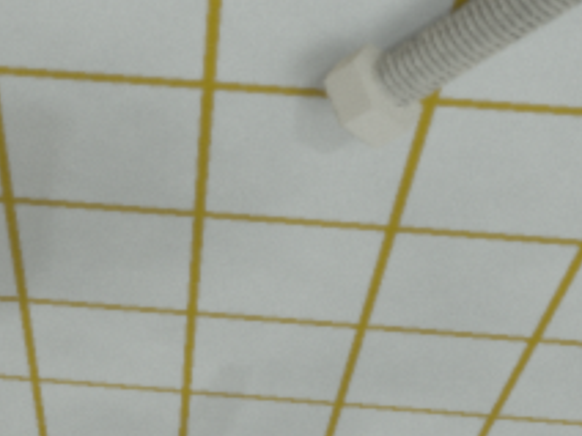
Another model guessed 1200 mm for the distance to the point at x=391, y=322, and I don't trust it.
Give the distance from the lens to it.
Approximately 221 mm.

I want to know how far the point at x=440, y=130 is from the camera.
Approximately 175 mm.

